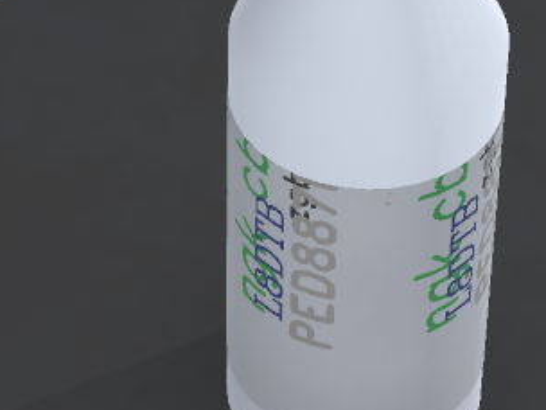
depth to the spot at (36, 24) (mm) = 895
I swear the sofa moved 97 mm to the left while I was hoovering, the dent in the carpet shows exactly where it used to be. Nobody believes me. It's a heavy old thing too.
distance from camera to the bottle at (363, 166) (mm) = 715
